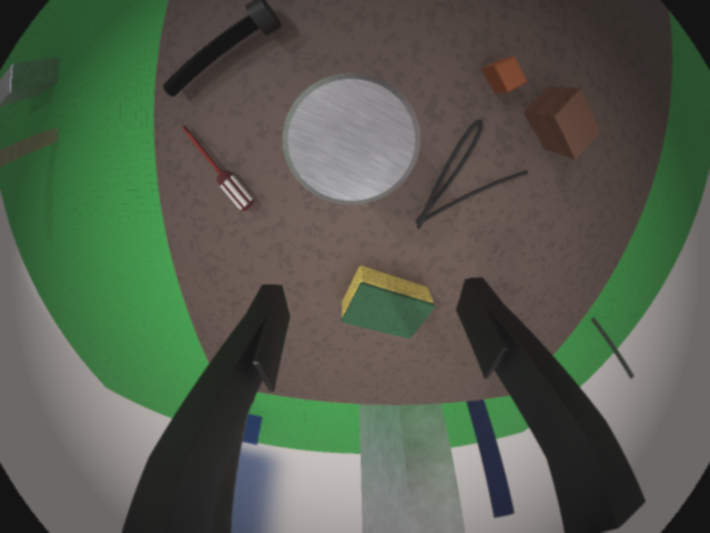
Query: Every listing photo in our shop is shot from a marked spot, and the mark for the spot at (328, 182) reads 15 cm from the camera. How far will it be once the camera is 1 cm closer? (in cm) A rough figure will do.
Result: 14 cm
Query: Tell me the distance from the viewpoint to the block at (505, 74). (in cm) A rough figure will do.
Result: roughly 17 cm
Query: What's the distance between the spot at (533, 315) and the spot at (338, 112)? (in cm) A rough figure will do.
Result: roughly 50 cm
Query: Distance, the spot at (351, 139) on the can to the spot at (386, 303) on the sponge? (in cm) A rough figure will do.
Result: roughly 22 cm
